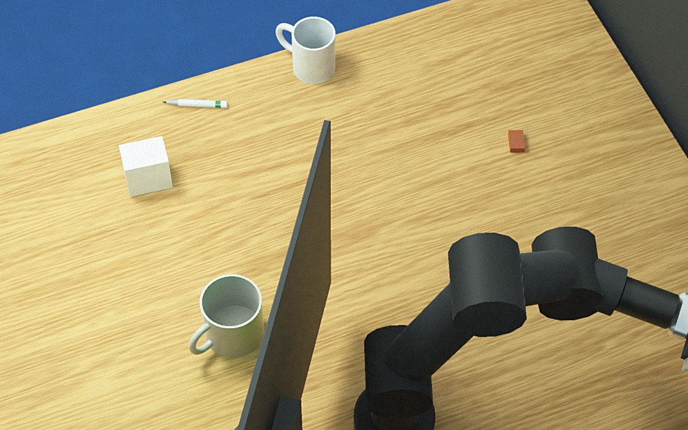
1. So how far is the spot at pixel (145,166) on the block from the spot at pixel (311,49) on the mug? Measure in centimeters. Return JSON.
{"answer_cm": 32}
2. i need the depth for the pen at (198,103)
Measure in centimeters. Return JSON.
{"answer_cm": 231}
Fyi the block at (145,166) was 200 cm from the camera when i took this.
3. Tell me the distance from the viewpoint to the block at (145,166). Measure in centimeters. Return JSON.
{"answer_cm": 200}
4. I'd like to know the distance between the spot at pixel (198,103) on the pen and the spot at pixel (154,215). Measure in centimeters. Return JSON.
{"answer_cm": 20}
